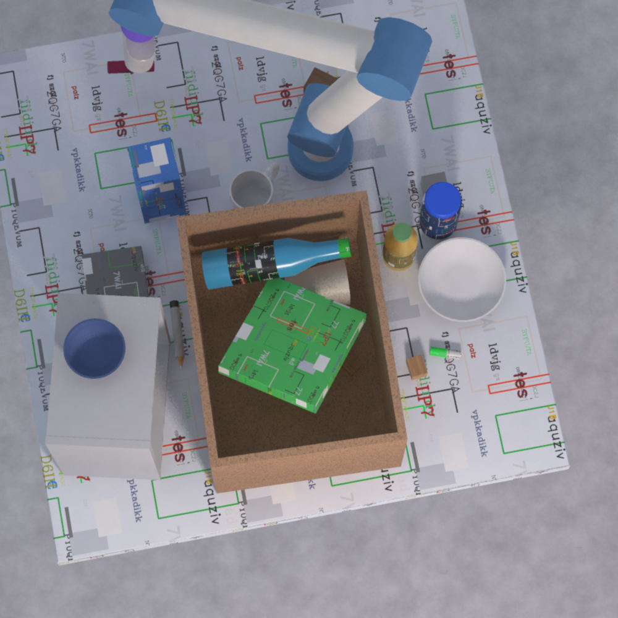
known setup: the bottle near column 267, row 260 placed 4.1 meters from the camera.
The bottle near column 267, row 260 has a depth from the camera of 4.1 meters.
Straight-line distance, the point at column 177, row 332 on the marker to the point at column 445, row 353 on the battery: 0.55 meters.
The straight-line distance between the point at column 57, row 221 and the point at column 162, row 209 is 0.24 meters.
